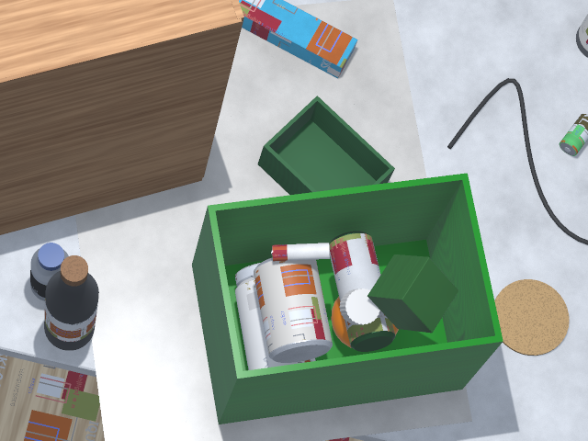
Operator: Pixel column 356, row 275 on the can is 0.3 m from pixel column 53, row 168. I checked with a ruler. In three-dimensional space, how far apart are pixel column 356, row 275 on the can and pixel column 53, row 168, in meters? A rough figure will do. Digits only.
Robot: 0.3
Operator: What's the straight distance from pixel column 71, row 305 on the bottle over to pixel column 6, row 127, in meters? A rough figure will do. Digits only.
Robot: 0.2
